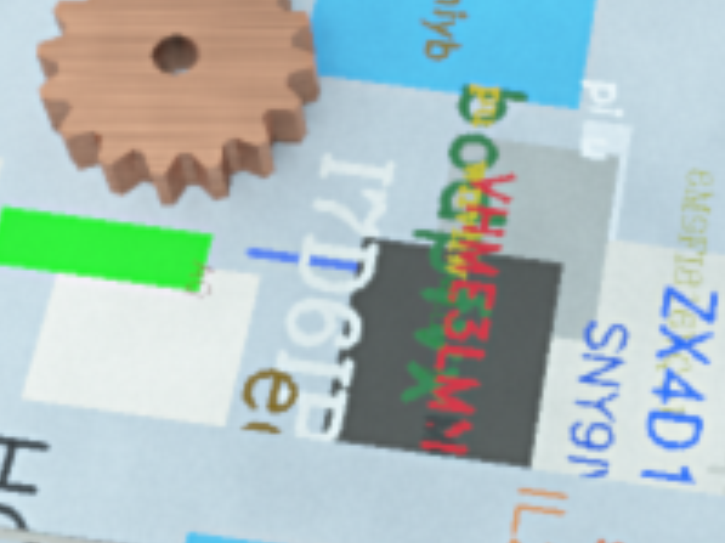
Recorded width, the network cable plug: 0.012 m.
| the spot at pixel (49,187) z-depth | 0.25 m |
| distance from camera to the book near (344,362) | 0.24 m |
